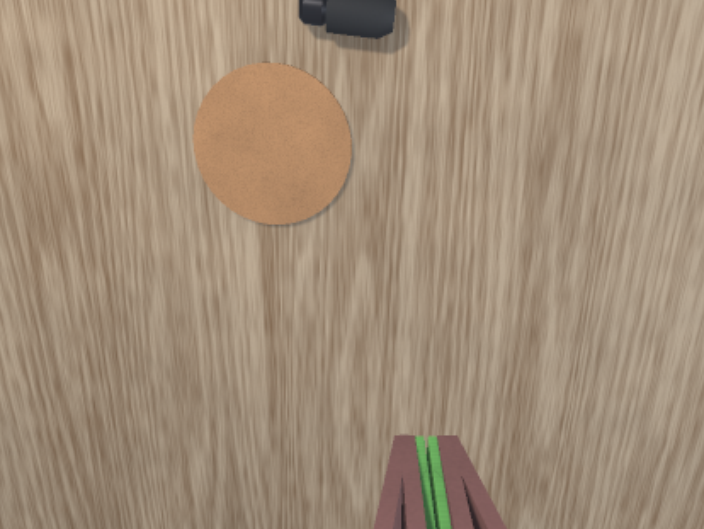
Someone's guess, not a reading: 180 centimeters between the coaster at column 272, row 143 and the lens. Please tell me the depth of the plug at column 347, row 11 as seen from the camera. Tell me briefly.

30 centimeters.

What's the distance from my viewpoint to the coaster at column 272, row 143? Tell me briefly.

Somewhere near 34 centimeters.

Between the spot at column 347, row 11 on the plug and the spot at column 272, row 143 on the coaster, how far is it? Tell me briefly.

Roughly 8 centimeters.

